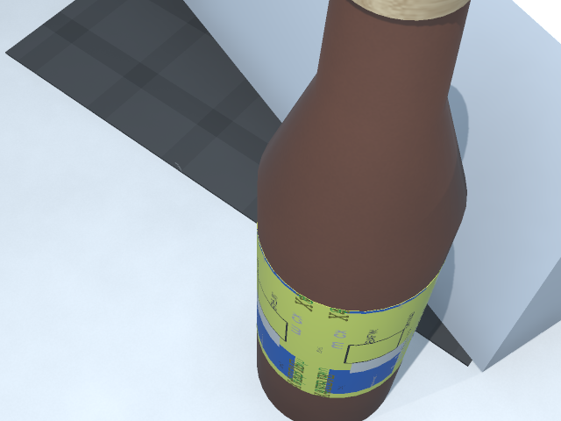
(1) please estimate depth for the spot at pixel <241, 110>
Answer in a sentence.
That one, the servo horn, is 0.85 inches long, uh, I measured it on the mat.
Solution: It's 16.2 inches away.
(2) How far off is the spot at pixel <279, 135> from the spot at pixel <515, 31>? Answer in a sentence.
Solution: It comes to 2.9 inches.
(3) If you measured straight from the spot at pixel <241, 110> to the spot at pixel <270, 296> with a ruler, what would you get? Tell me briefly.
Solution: Estimated: 7.2 inches.
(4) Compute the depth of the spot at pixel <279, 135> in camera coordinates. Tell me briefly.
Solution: About 8.3 inches.
